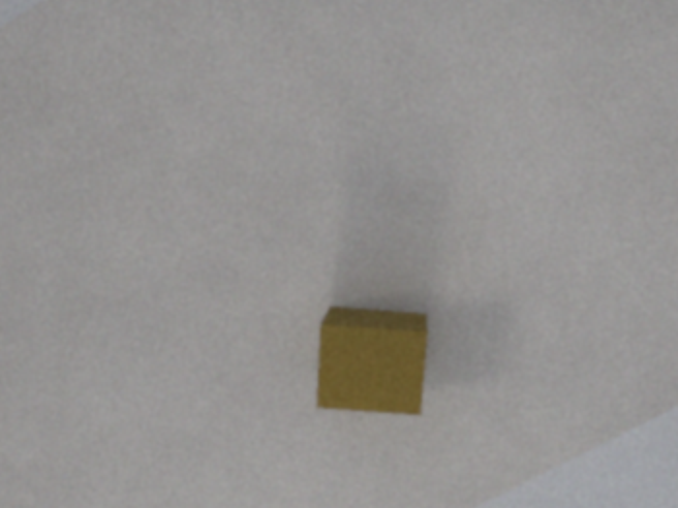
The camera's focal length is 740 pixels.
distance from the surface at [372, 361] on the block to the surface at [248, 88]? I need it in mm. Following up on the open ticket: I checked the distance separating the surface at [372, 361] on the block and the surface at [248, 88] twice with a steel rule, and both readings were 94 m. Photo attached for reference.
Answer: Roughly 94 millimetres. The 94 m figure must have the wrong number or unit.
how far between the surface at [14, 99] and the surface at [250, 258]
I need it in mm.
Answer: ~86 millimetres
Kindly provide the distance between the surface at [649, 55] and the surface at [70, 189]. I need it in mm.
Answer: ~188 millimetres
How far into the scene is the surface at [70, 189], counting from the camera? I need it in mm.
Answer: ~253 millimetres
